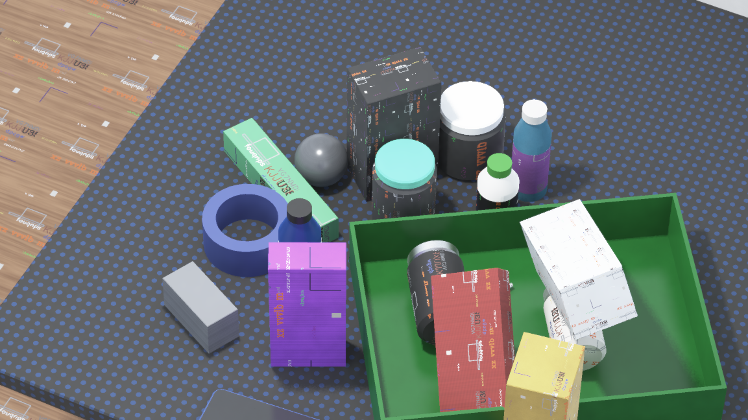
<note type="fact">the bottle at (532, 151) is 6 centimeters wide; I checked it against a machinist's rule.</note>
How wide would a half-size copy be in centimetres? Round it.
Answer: 3 centimeters
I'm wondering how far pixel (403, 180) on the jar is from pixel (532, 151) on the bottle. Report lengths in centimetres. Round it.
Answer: 22 centimeters
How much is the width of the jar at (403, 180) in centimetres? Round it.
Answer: 10 centimeters
